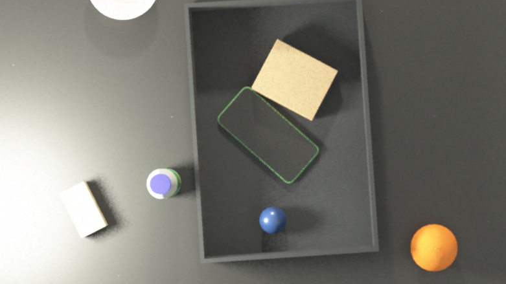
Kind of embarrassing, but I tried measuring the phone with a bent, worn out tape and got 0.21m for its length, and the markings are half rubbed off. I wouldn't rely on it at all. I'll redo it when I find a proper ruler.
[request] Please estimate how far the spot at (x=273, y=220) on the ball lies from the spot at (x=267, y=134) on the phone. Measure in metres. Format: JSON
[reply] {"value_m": 0.13}
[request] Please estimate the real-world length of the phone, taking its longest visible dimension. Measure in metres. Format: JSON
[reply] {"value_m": 0.15}
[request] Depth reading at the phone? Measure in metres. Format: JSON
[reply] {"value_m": 2.76}
